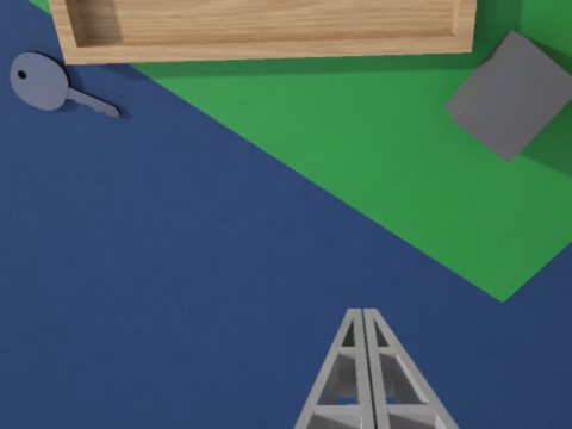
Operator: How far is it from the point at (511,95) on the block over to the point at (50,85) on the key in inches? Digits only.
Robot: 8
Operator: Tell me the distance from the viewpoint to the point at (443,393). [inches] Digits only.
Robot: 12.8
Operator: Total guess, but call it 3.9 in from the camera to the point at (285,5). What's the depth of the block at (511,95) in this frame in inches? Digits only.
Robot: 8
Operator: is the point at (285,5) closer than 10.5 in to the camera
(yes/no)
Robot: yes
